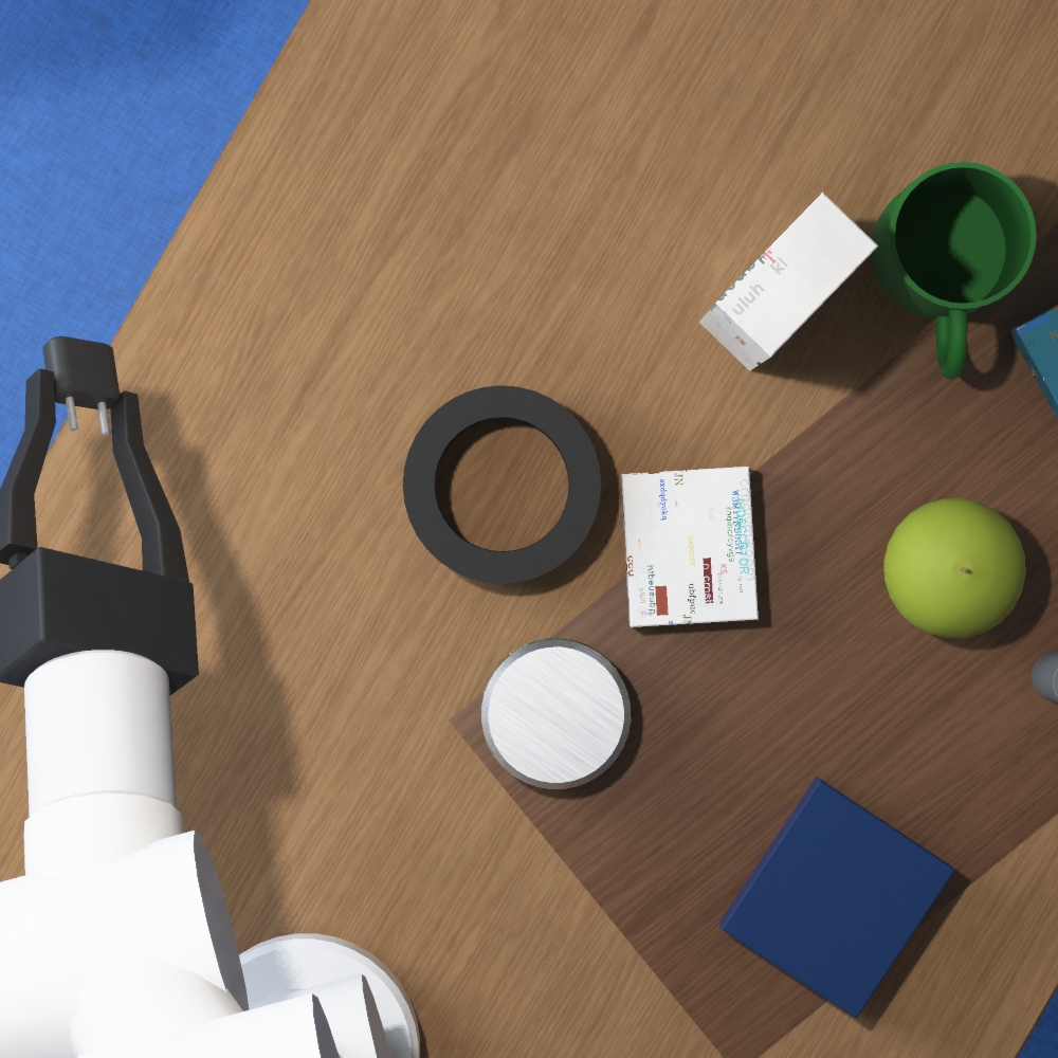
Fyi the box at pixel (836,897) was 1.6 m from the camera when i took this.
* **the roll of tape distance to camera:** 1.59 m
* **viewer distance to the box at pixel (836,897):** 1.6 m
